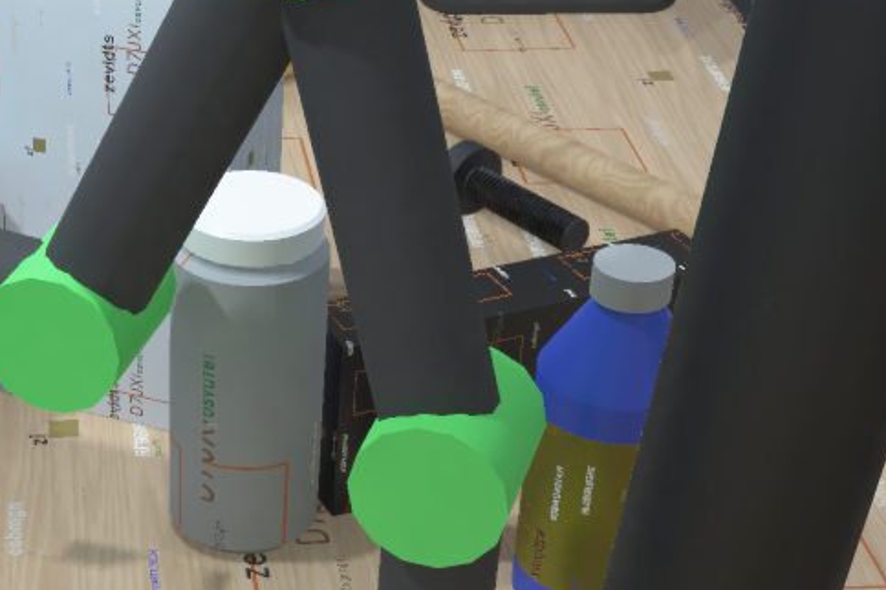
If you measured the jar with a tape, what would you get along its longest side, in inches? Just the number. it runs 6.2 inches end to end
6.2
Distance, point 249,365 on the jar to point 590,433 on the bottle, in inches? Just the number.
5.3
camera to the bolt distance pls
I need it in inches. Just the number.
43.1
